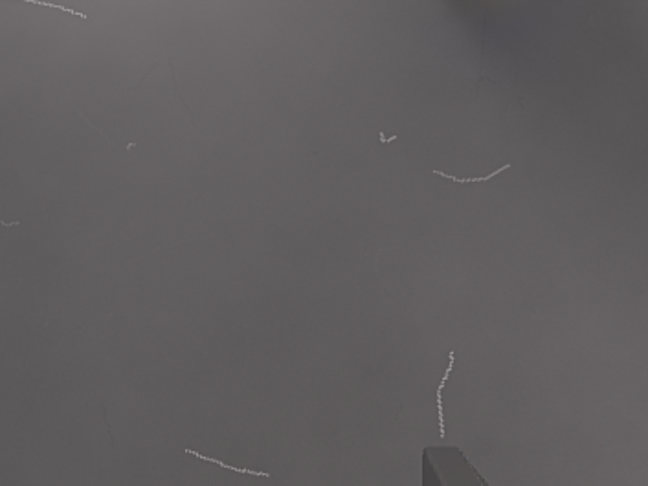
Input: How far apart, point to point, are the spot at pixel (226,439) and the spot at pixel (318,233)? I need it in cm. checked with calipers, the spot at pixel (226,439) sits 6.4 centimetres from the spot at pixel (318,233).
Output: I get 6.4 centimetres.
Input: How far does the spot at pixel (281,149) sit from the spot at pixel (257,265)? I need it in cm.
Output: Straight line: 3.5 centimetres.
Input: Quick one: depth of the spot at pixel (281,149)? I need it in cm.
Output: Depth: 26.7 centimetres.
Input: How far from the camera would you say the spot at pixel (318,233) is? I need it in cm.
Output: That's 26.3 centimetres.
